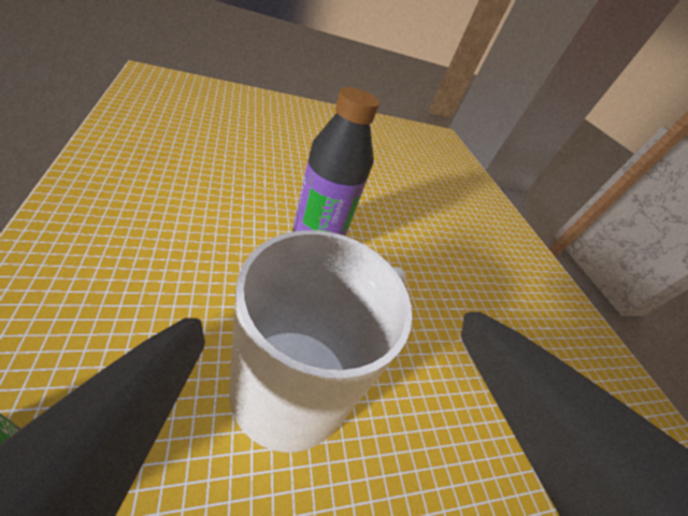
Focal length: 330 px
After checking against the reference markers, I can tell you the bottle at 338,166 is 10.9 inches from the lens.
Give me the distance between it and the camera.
10.9 inches
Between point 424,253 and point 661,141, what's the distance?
58.7 inches
